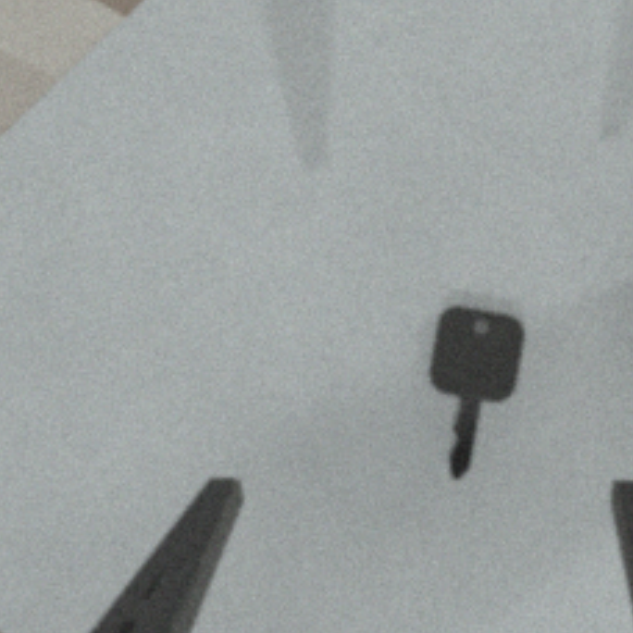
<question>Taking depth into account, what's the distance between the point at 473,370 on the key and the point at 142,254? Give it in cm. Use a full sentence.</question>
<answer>Measured point to point, the point at 473,370 on the key and the point at 142,254 are 8.4 centimeters apart.</answer>
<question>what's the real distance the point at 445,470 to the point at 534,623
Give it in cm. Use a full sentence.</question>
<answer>Between the point at 445,470 and the point at 534,623, the distance is 4.4 centimeters.</answer>
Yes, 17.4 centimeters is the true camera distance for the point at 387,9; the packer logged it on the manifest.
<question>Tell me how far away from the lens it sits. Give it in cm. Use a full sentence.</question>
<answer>The depth of the point at 387,9 is 17.4 centimeters.</answer>
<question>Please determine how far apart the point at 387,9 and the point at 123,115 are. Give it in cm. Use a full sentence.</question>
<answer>The point at 387,9 and the point at 123,115 are 6.8 centimeters apart.</answer>
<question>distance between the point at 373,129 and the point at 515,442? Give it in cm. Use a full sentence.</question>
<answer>Taking depth into account, the point at 373,129 and the point at 515,442 are 8.6 centimeters apart.</answer>
